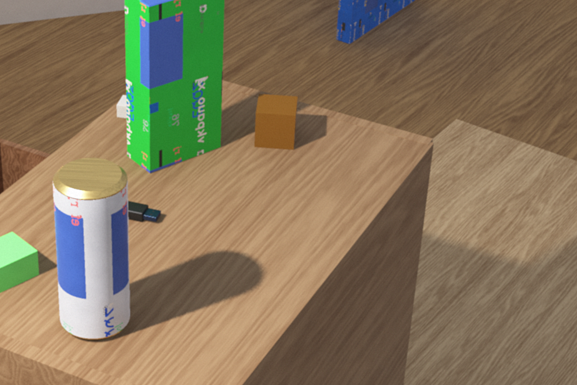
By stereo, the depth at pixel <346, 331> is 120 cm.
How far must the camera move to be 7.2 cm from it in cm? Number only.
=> 112.8
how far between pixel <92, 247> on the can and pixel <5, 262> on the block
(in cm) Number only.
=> 12.3
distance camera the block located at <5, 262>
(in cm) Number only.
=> 105.8
